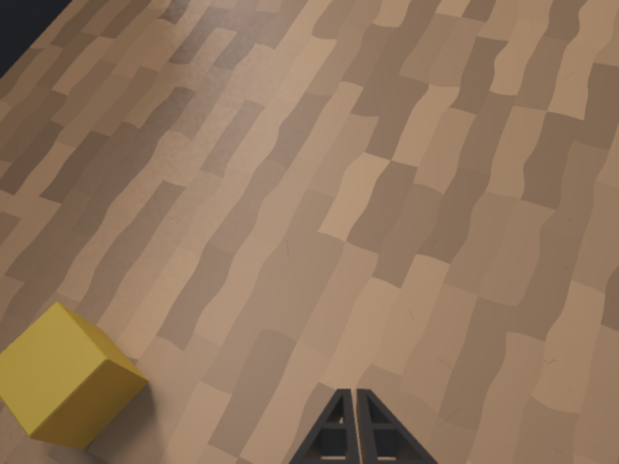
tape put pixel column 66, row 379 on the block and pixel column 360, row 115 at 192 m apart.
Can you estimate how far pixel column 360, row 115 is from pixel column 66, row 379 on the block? That 192 m doesn't fit this picture. I'd estimate 192 mm.
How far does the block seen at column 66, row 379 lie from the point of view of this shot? 200 mm
